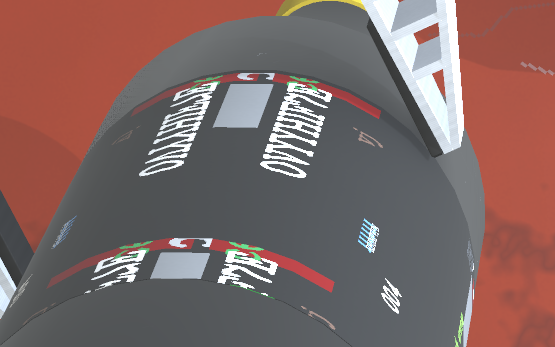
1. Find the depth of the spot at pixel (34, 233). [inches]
About 33.8 inches
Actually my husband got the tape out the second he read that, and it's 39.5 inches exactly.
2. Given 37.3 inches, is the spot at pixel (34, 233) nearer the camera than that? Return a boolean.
False
